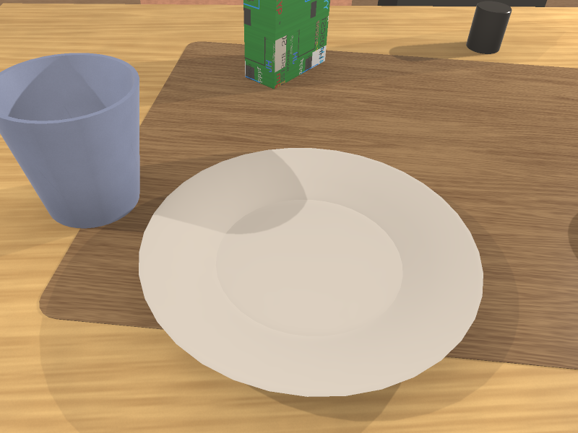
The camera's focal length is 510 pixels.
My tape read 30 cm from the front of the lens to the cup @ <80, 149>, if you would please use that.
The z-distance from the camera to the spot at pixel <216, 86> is 50.9 cm.
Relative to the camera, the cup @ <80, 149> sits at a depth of 30 cm.
